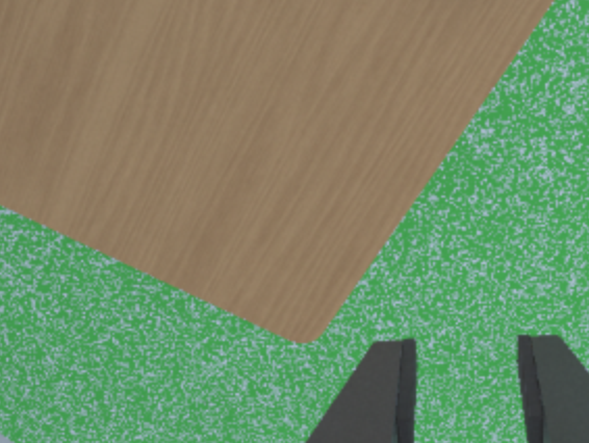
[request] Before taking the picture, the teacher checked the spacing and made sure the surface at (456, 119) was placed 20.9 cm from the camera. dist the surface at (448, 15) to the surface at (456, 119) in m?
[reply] I get 0.03m.
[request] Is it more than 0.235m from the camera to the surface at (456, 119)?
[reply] no
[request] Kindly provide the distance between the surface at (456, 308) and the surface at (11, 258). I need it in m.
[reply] It comes to 0.148m.
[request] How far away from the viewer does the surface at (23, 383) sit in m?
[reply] Depth: 0.287m.
